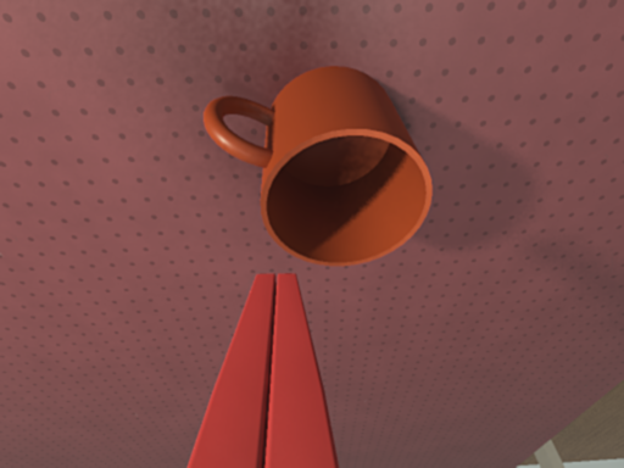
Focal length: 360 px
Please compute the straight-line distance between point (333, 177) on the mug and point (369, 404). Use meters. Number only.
0.428
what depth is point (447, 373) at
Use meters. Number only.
0.506
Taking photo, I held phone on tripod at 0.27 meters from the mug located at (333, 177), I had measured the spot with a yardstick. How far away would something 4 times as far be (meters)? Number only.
1.08
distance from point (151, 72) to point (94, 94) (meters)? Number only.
0.04
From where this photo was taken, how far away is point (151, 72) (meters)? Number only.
0.217
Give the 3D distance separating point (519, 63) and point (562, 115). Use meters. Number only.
0.056
